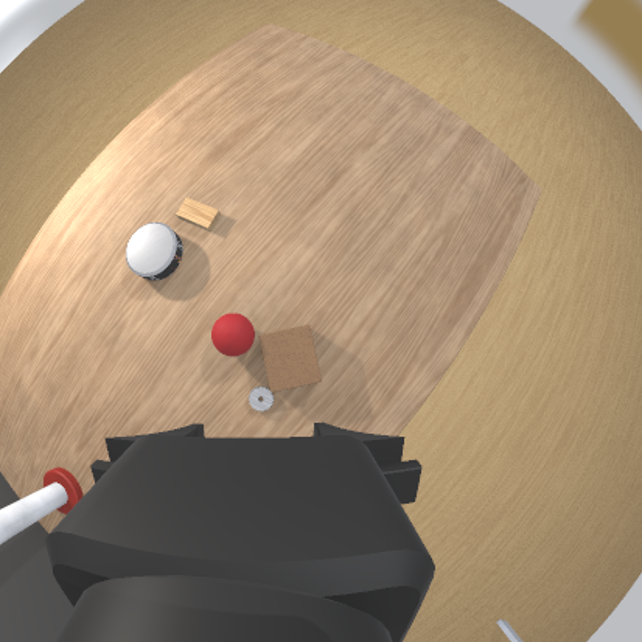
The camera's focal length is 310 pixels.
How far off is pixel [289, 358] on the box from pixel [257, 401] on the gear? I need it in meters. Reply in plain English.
It's about 0.079 m.
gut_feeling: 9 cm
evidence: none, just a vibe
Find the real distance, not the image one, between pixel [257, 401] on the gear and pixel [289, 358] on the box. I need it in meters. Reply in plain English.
About 0.079 m apart.
